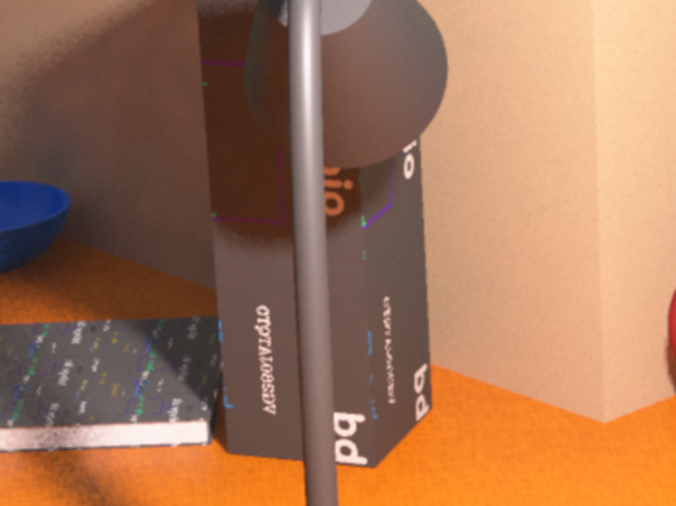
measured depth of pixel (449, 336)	1.41 m
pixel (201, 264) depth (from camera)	1.54 m
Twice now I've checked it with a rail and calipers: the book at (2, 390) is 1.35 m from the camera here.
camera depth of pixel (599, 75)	1.26 m
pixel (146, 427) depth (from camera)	1.31 m
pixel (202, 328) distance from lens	1.41 m
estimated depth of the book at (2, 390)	1.35 m
